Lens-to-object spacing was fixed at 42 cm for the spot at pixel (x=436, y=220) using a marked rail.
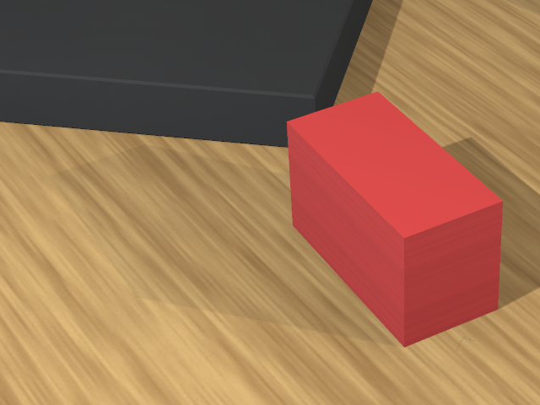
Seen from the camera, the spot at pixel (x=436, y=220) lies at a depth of 42 cm.
